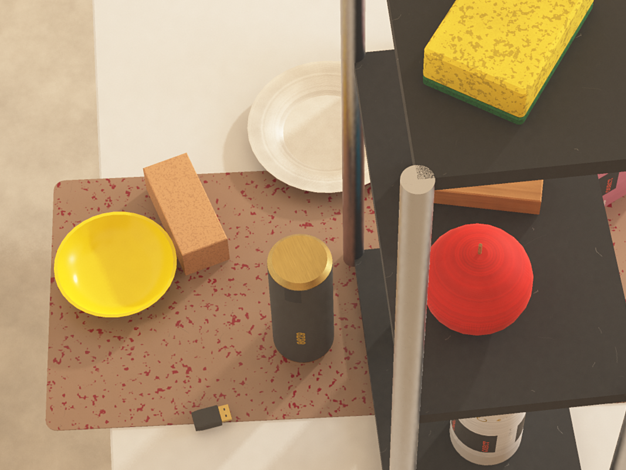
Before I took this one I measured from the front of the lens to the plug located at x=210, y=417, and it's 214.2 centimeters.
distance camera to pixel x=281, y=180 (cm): 230.2
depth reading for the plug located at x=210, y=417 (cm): 214.2
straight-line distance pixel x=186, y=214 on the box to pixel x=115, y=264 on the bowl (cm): 10.9
